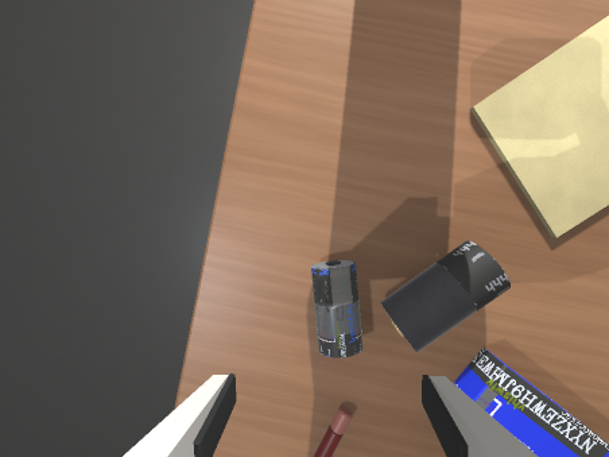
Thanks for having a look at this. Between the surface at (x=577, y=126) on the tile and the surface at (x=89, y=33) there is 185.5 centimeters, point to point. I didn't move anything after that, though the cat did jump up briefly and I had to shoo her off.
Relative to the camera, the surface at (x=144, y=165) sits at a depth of 145 centimeters.
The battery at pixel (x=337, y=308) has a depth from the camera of 22.2 centimeters.
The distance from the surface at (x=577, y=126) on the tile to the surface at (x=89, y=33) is 185.5 centimeters.
